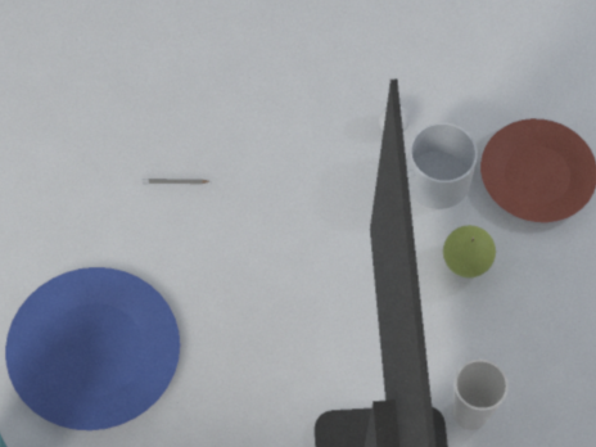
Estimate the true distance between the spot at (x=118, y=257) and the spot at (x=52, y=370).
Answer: ~0.6 ft
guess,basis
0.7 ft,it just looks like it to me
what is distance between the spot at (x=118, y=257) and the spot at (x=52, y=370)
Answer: I get 0.6 ft.
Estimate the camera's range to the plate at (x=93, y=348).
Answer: The camera is 6.6 ft from the plate at (x=93, y=348).
